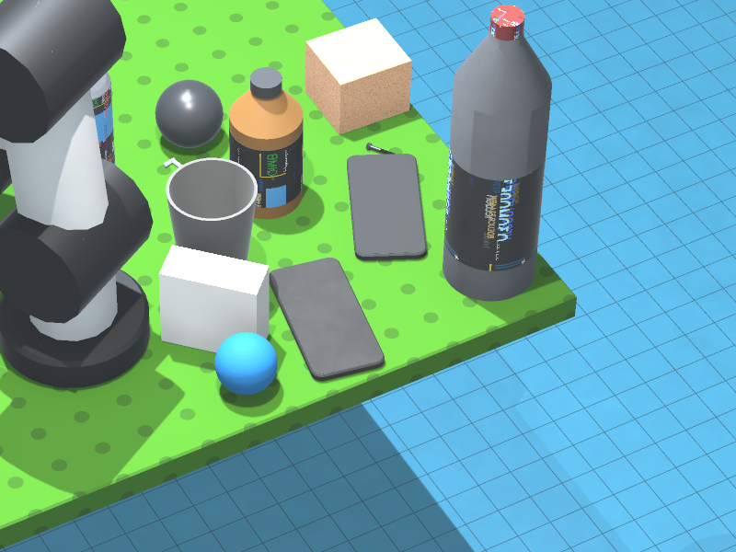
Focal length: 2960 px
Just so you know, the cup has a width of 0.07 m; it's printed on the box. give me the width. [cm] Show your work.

Real size = 7.0 cm (your figure)
So the width is 7.0 cm.
